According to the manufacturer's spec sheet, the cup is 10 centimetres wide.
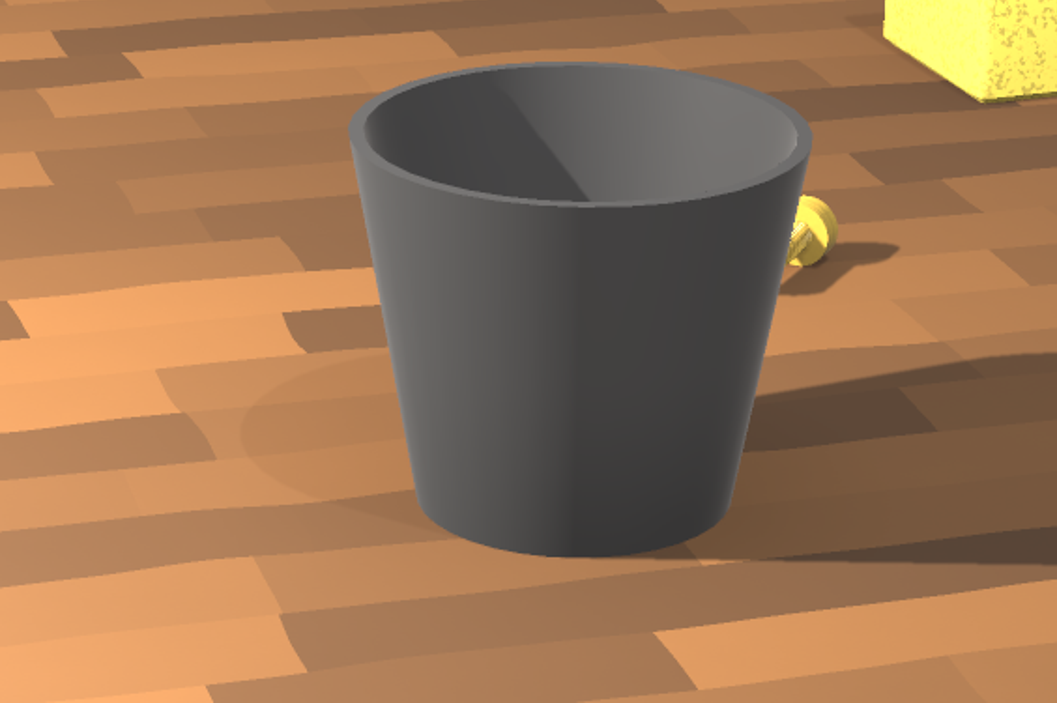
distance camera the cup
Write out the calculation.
True span ≈ 10.0 cm (from the question)
Edge pixels: (382, 310), (773, 310)
Apparent span = 773 - 382 = 391 px
Focal length ≈ 4120 px
Depth = focal length · true span / apparent span = 4120 · 10.0 / 391 = 105.4 cm
